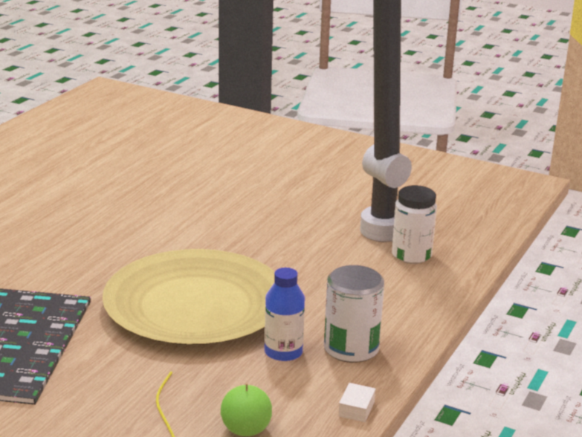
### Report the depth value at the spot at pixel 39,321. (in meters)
1.52

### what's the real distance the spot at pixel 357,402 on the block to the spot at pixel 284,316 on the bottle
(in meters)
0.15

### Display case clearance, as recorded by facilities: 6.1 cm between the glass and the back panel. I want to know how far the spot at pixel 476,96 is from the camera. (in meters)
4.61

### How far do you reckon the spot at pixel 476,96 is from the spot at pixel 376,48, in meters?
3.04

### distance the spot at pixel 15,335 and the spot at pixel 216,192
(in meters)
0.53

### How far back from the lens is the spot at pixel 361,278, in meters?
1.45

